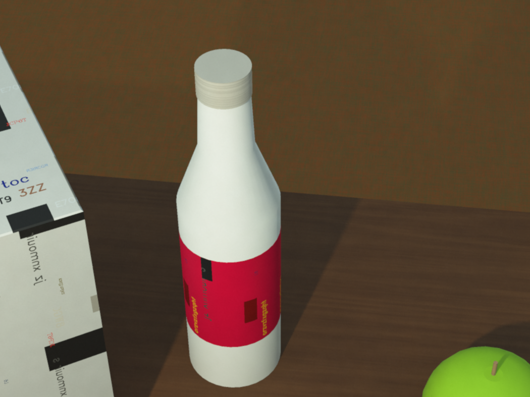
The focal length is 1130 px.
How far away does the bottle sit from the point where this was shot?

627 millimeters

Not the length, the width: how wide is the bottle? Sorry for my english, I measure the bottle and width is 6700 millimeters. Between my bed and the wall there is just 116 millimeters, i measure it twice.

About 58 millimeters, going by the photo. Is 6700 millimeters a typo?

